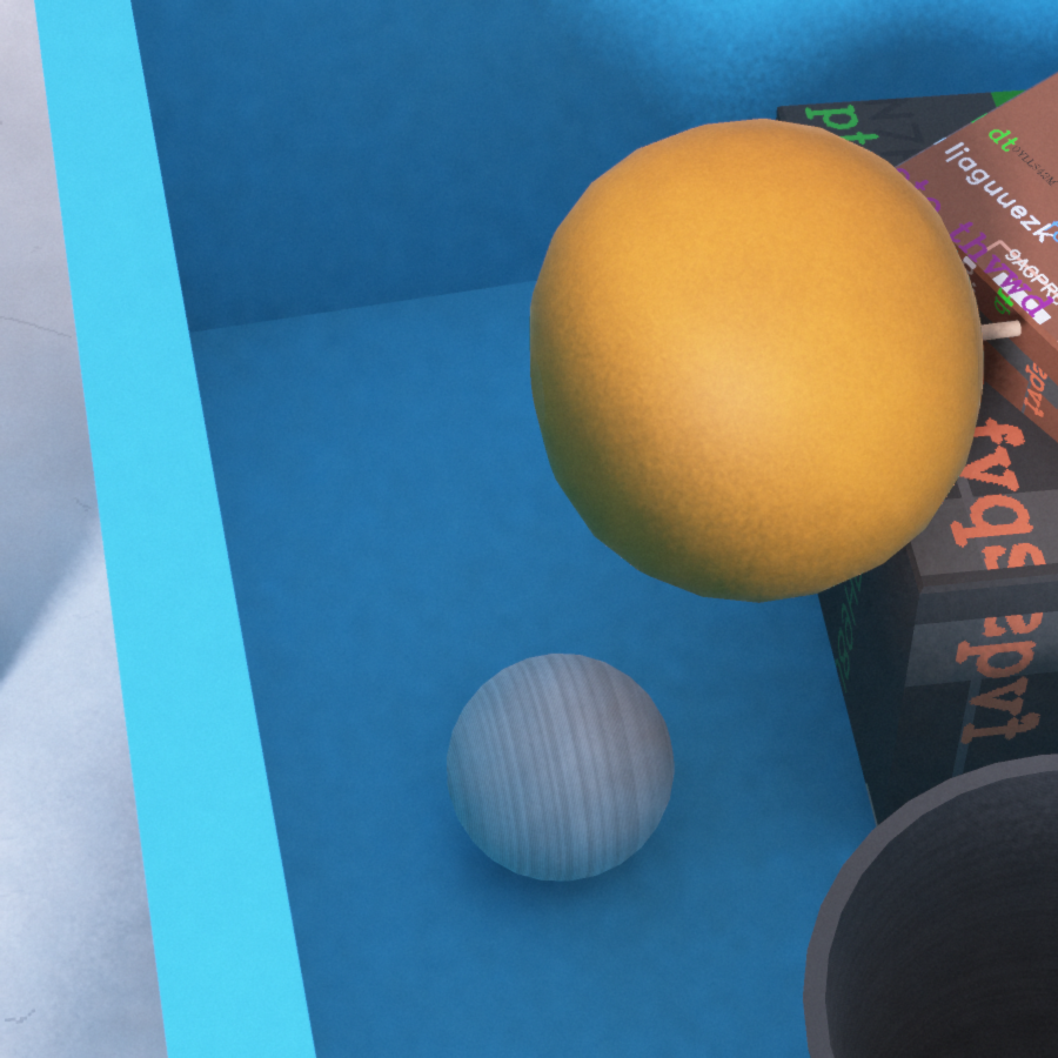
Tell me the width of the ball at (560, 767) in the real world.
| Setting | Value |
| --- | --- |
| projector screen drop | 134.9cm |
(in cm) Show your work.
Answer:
Depth: about 39.0 cm
Edges: (480, 848), (640, 687)
Size in the image = sqrt((640 - 480)^2 + (848 - 687)^2) = 227 px
Focal length: about 2260 px
Physical size = depth * size in the image / focal length = 39.0 * 227 / 2260 = 3.9 cm
